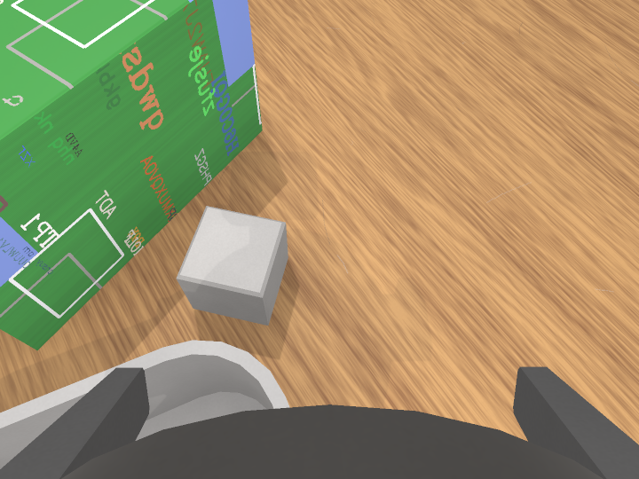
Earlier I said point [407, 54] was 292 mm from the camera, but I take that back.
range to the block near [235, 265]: 185 mm.
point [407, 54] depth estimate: 299 mm.
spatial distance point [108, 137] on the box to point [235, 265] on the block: 66 mm.
